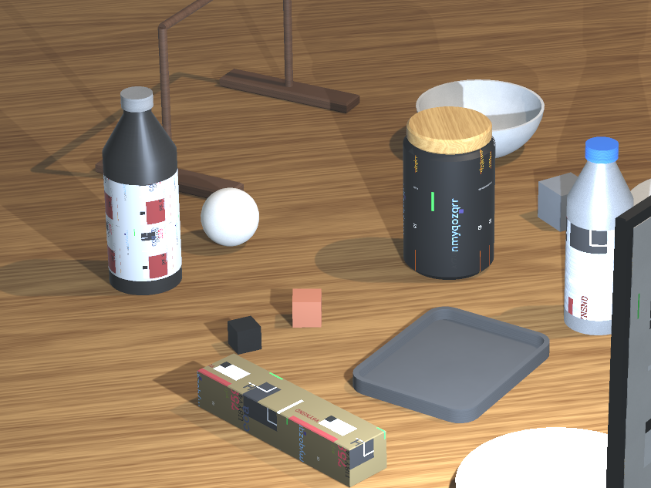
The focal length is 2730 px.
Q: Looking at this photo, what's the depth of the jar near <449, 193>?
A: Estimated at 256 centimetres.
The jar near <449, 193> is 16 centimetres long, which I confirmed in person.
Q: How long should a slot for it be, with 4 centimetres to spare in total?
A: Going by the figure you gave, it's 20 centimetres.
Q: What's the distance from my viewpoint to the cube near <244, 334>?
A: It's 241 centimetres away.
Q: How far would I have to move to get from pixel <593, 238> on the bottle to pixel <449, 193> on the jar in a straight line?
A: It comes to 16 centimetres.
